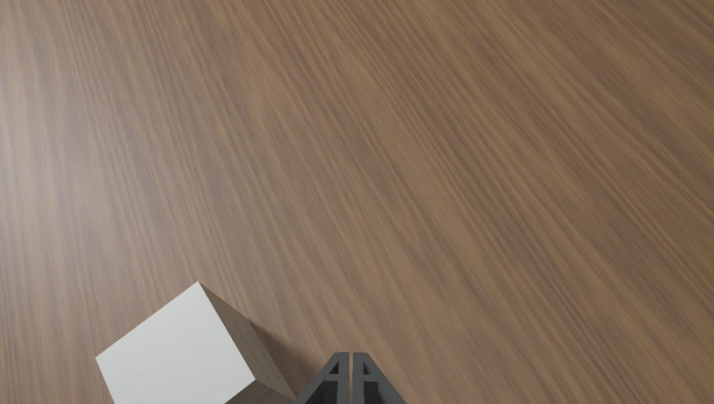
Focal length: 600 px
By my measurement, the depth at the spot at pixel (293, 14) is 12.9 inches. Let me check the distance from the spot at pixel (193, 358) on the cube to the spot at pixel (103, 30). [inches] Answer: approx. 9.7 inches
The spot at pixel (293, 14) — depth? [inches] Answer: 12.9 inches
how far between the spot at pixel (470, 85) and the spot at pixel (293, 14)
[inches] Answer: approx. 4.4 inches
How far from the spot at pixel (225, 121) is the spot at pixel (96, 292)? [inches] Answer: approx. 4 inches
